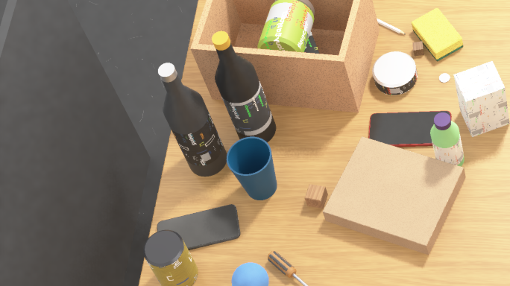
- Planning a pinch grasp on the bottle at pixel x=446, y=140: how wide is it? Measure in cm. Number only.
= 5
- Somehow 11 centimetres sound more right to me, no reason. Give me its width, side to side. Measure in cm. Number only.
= 5
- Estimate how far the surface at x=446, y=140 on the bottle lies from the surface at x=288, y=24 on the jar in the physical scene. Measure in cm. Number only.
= 38
